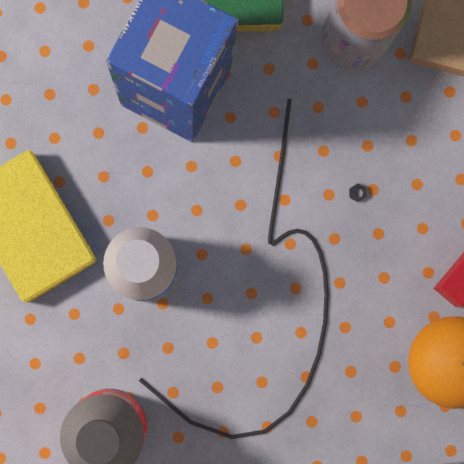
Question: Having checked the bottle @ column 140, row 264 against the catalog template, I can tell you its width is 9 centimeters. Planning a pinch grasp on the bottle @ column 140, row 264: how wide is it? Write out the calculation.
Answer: Real span ≈ 9.0 cm (your figure)
No estimate is needed, so the answer is 9.0 cm.
